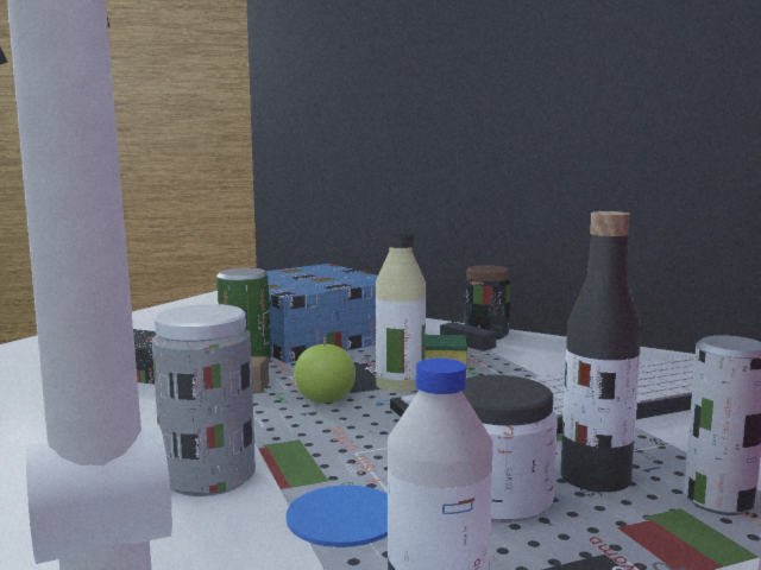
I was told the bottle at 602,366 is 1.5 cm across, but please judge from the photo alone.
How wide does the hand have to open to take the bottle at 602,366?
~5.8 cm.
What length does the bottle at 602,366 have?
~23.3 cm.
